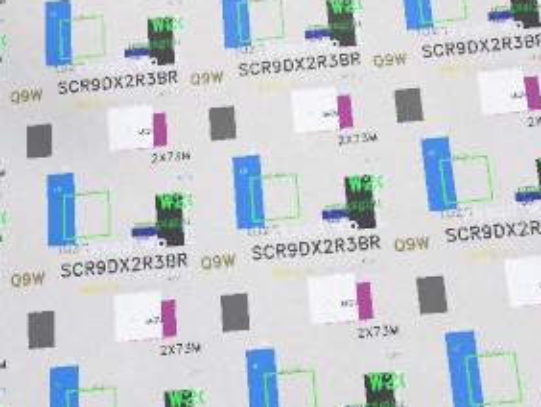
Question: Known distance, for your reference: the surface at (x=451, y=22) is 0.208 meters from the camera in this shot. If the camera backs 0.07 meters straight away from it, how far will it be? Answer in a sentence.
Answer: It works out to 0.278 meters.

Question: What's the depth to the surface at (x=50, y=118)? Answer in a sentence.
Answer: It's 0.215 meters away.

